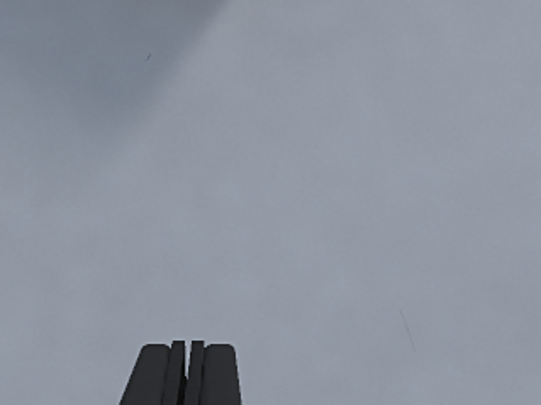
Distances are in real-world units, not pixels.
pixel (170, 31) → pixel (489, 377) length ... 139 millimetres.
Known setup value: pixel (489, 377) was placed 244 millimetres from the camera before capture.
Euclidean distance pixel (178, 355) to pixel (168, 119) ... 91 millimetres.
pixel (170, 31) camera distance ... 203 millimetres.
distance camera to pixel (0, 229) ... 219 millimetres.
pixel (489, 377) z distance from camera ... 244 millimetres.
